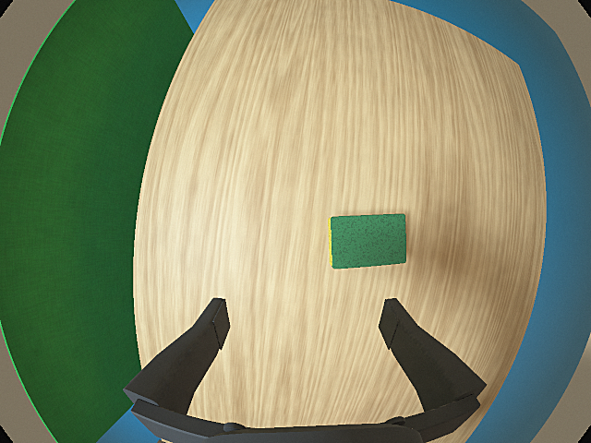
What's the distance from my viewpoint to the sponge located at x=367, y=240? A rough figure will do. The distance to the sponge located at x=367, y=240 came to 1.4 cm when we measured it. It looks closer to 26 cm, so I'd double-check that 1.4 cm.
